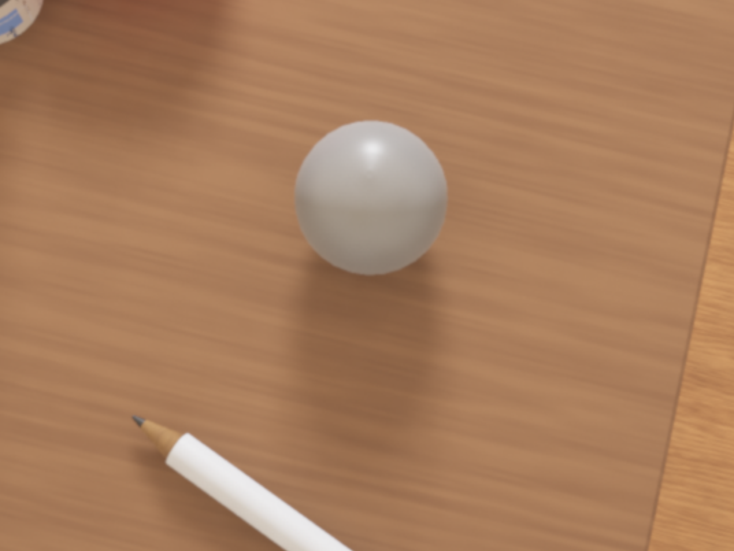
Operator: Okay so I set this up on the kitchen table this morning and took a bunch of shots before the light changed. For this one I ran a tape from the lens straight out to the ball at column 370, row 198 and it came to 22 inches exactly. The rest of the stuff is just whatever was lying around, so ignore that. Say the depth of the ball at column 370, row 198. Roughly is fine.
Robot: 22 inches
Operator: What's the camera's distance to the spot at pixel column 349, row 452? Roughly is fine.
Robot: 23 inches
